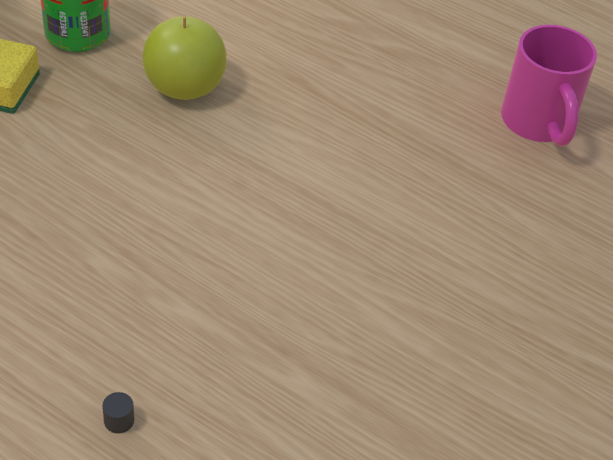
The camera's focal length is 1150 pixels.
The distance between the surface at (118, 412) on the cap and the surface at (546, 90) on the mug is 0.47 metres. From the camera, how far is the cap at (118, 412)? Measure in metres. 0.796 metres.
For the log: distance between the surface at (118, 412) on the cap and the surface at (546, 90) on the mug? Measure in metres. 0.47 metres.
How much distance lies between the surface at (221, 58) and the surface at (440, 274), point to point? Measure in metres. 0.278 metres.
